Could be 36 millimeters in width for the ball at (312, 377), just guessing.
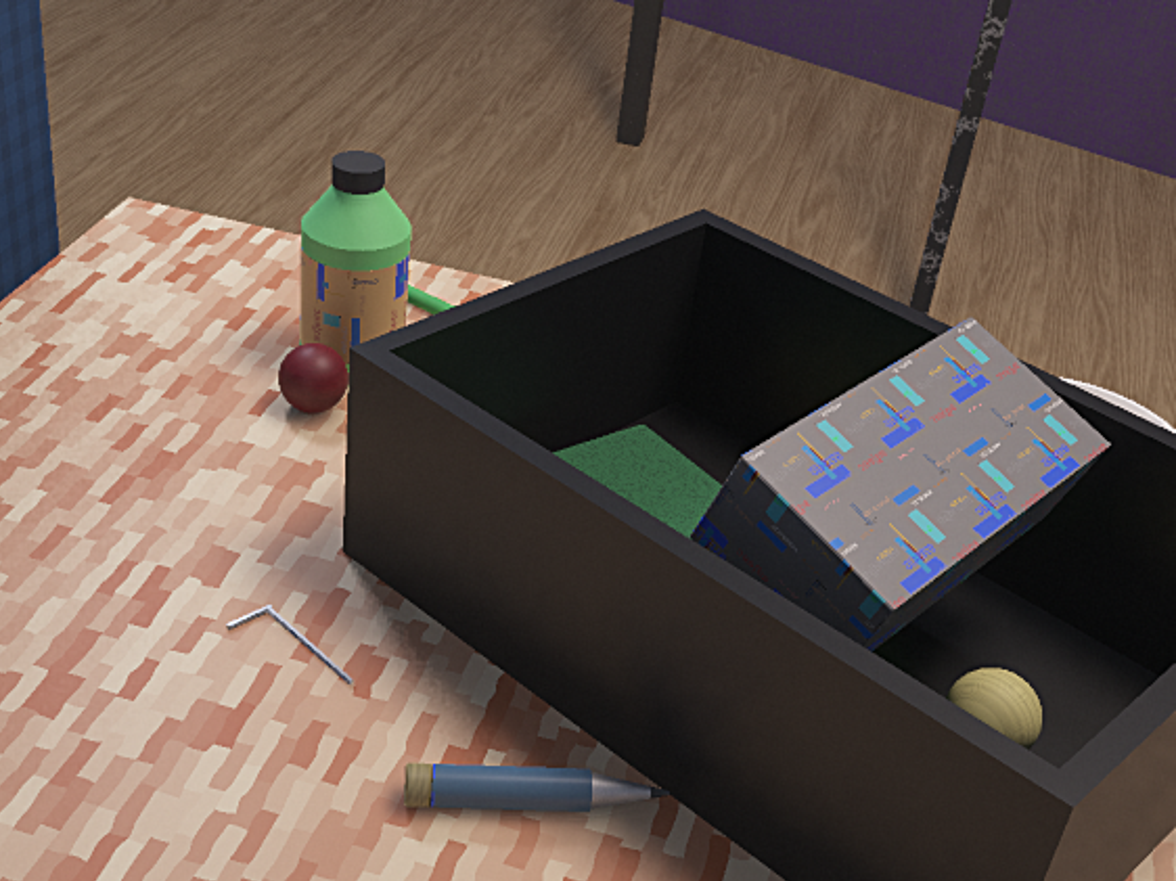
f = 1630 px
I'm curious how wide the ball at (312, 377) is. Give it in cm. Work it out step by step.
Distance: about 91.2 cm
Edge pixels: (288, 353), (337, 402)
Size in the image = sqrt((337 - 288)^2 + (402 - 353)^2) = 69 px
Actual size = distance * size in the image / focal length = 91.2 * 69 / 1630 = 3.9 cm
